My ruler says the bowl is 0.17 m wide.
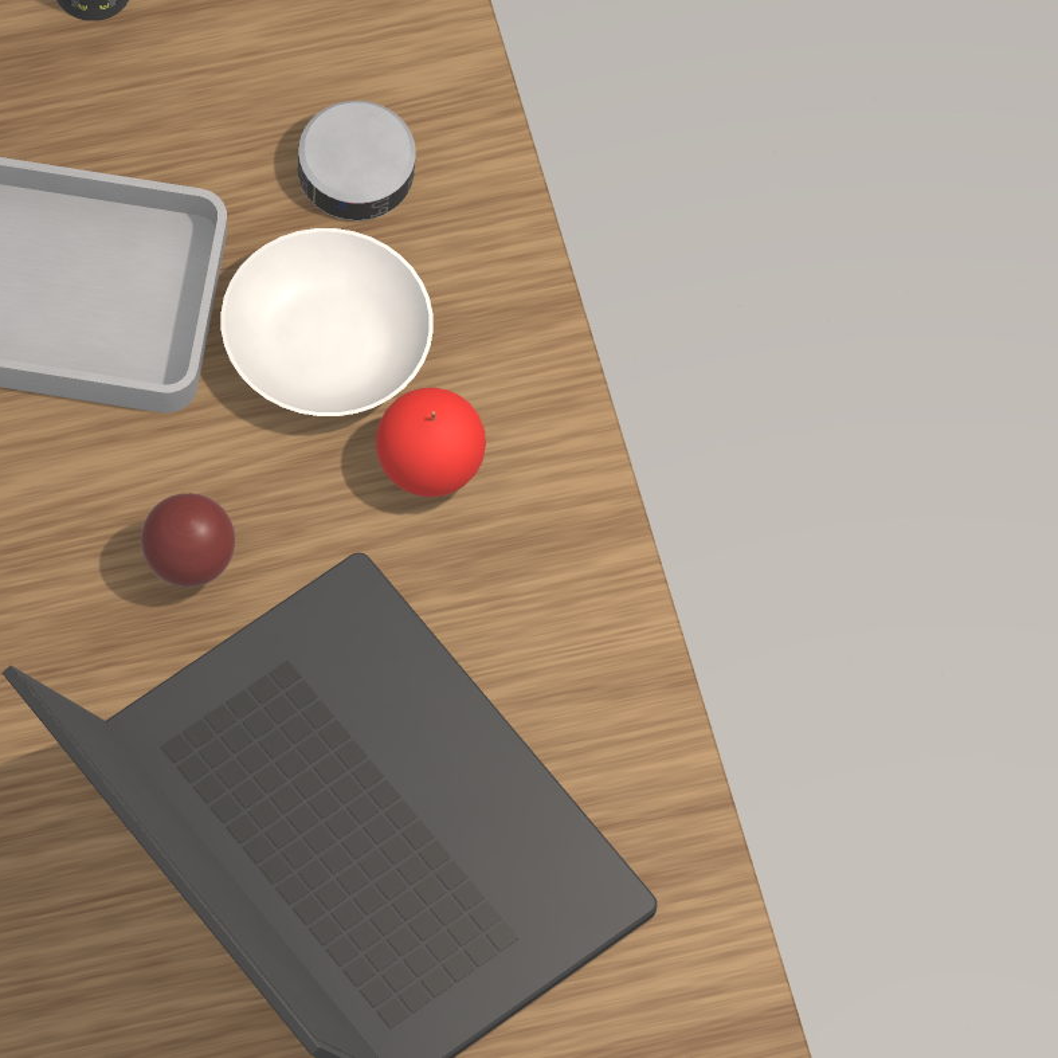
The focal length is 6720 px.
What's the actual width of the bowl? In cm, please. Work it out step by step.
Actual size = 17.0 cm (given)
There's nothing to calculate: the width is 17.0 cm.
